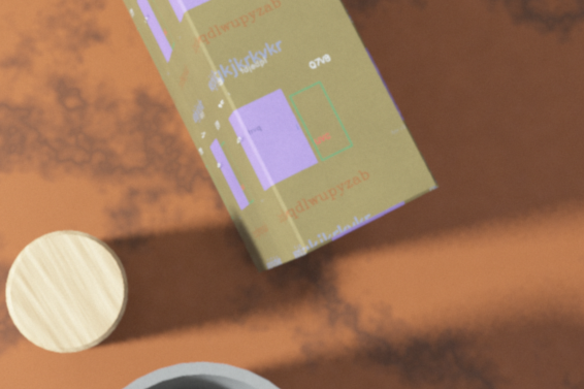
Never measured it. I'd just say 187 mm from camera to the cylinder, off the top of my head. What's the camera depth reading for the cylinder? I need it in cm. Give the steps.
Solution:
Physical size ≈ 3.4 cm
Opposite edges: (23, 334), (110, 248)
Apparent size = √((110 - 23)² + (334 - 248)²) = 122 px
Focal length ≈ 1290 px
Distance = focal length · physical size / apparent size = 1290 · 3.4 / 122 = 36.0 cm
